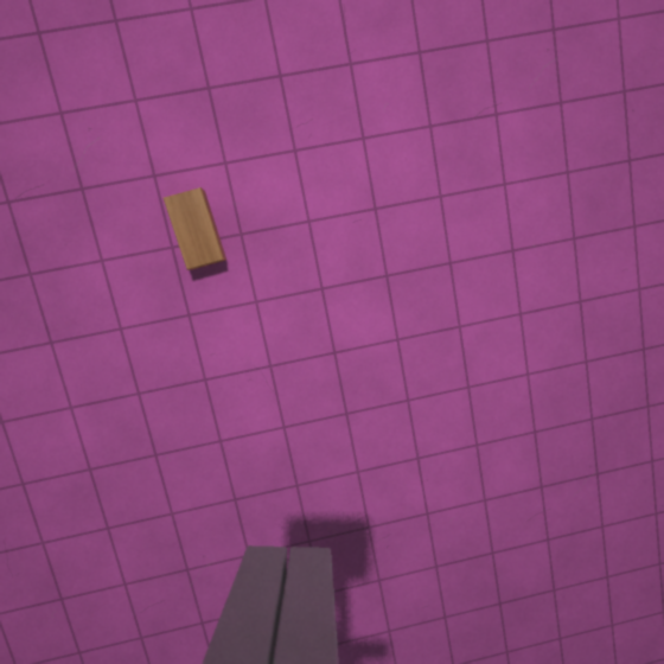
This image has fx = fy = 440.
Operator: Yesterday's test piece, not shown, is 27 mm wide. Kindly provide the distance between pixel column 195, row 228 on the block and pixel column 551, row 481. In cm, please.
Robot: It comes to 37.4 cm.
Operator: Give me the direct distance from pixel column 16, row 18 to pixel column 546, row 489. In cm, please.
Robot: approx 55.6 cm
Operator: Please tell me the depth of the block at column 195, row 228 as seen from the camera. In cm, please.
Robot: I'd estimate 31.9 cm.
